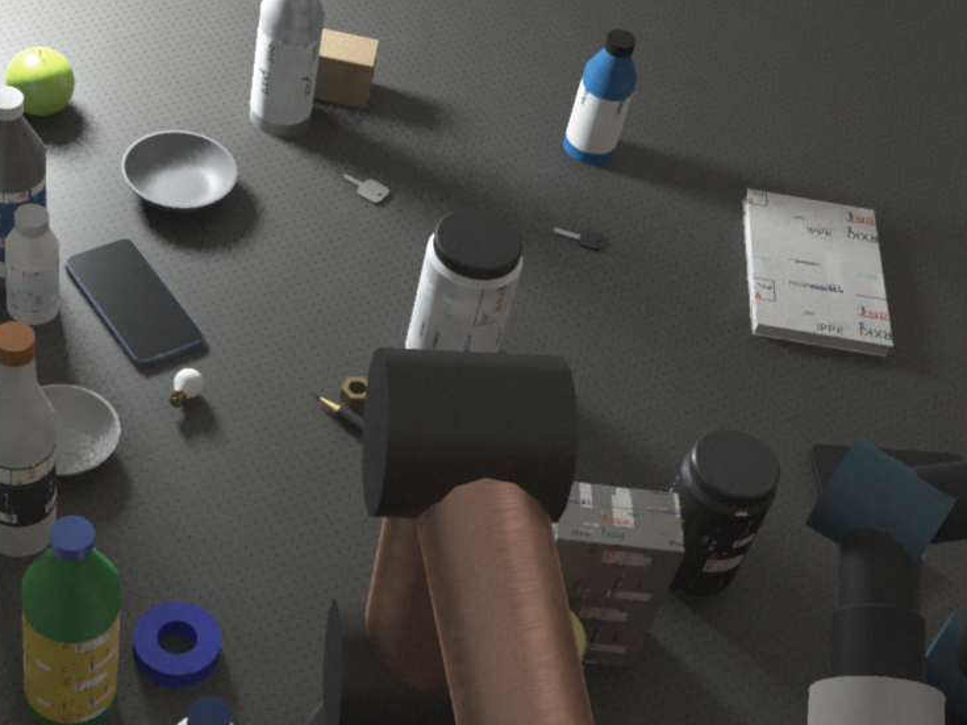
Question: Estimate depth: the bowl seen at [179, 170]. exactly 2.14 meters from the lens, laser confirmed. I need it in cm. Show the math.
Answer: Depth ~ 214.0 cm (given)
There's nothing to calculate: the depth is 214.0 cm.
